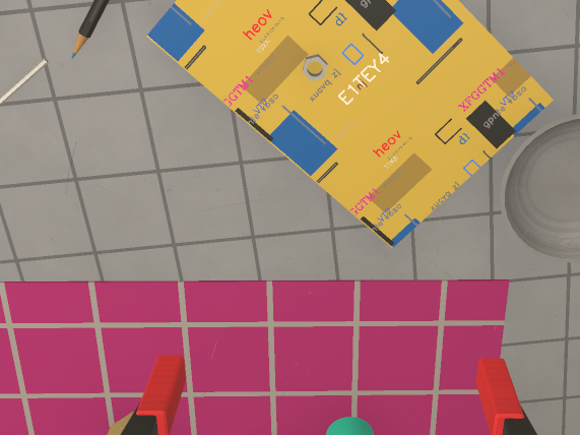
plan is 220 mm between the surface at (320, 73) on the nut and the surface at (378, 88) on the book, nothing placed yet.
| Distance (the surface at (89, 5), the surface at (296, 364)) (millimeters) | 273 |
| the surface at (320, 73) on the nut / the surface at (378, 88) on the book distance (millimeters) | 36 |
